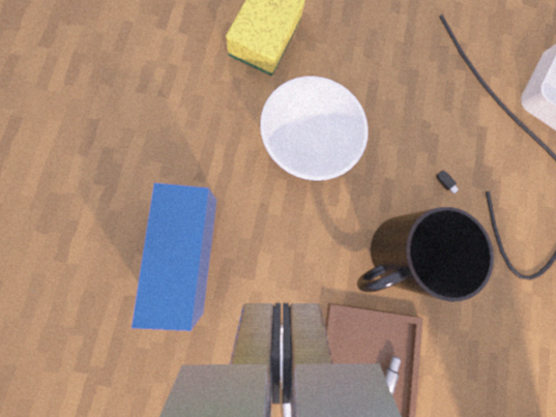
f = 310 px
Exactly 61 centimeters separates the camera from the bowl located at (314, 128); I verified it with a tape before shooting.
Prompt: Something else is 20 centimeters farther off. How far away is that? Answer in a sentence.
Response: That would be 81 centimeters.

